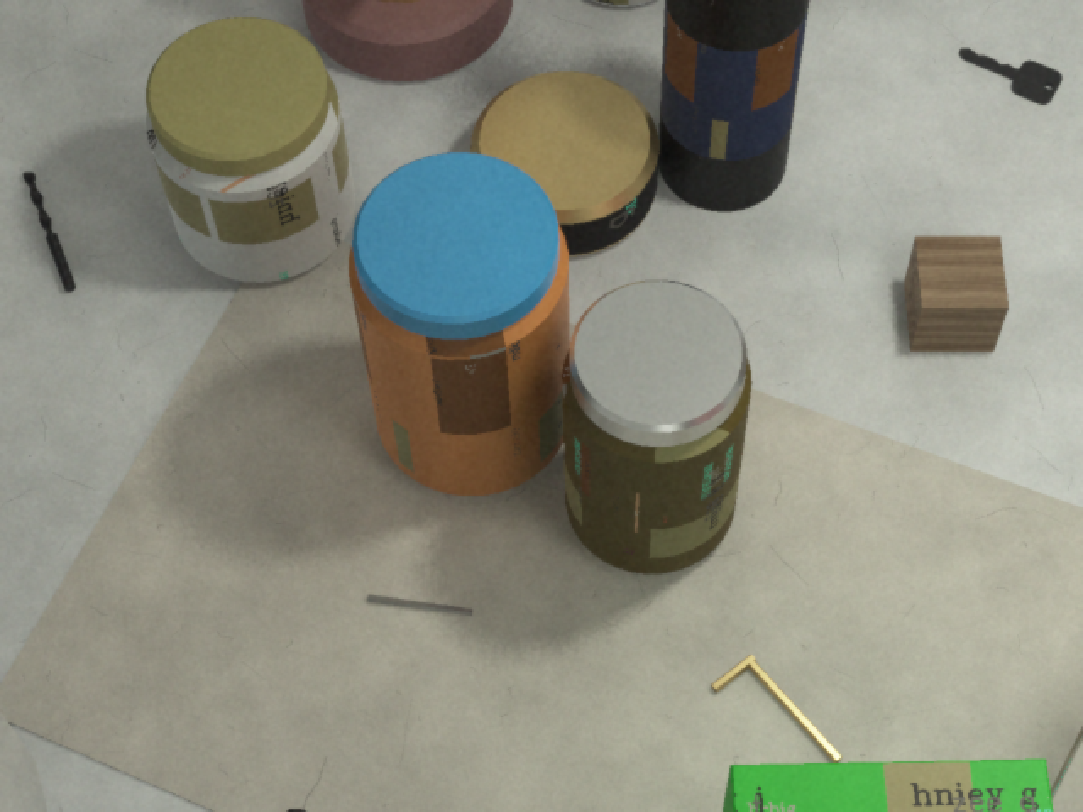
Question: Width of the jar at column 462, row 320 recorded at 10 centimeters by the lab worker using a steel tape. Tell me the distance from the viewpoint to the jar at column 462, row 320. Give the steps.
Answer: Physical size ≈ 10.0 cm (given)
Opposite edges: (359, 326), (568, 321)
Size in the image = √((568 - 359)² + (326 - 321)²) = 209 px
Focal length ≈ 2040 px
Distance = focal length × physical size / size in the image = 2040 × 10.0 / 209 = 97.6 cm
